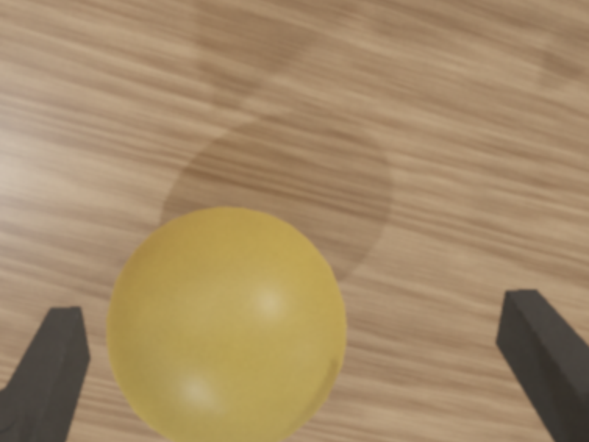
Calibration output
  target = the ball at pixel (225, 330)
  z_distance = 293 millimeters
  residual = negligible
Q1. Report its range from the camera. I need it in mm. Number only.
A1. 293

